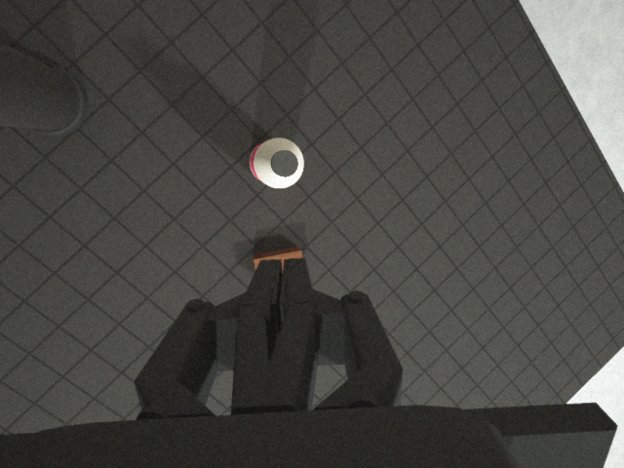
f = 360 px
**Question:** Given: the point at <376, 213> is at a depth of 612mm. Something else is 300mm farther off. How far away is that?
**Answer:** 912mm

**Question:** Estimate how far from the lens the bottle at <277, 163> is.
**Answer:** 408mm

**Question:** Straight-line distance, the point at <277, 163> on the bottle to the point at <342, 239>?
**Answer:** 236mm

